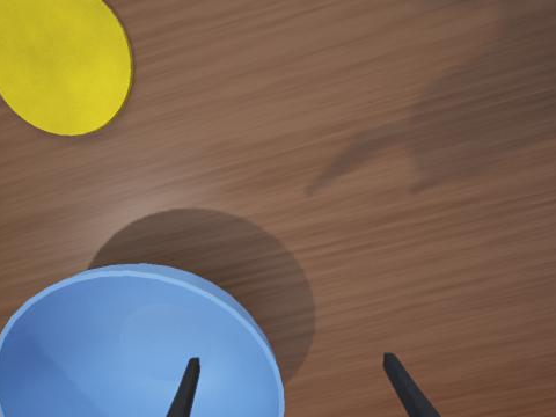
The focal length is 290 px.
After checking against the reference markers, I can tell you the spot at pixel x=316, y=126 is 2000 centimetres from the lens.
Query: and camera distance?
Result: It looks closer to 19.1 centimetres, so I'd double-check that 2000 centimetres.
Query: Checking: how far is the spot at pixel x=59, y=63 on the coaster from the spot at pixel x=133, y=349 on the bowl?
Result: approx. 20.5 centimetres
